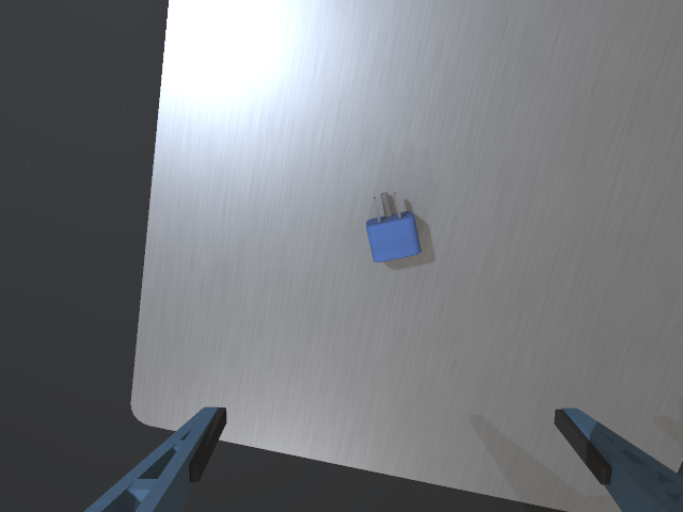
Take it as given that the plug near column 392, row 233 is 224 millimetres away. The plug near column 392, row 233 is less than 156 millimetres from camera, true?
No.

